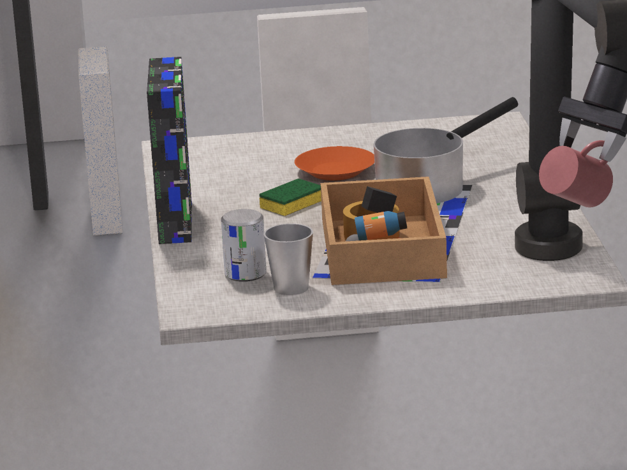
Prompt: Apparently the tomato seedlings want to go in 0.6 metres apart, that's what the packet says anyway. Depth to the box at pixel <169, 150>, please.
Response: 3.78 metres.

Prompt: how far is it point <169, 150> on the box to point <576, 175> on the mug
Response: 0.81 metres.

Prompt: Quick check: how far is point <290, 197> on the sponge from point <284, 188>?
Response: 0.05 metres.

